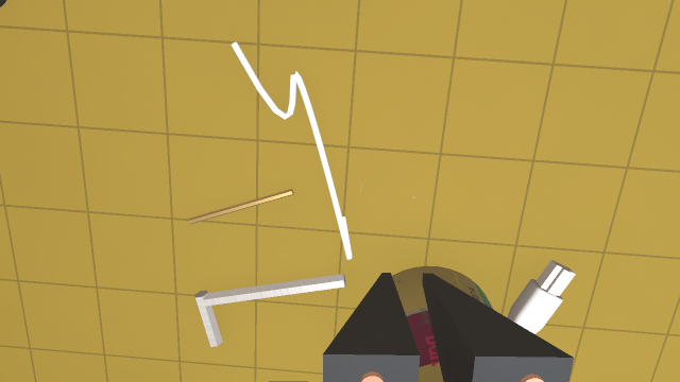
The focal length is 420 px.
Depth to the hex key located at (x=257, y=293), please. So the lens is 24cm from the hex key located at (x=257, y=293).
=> 24cm
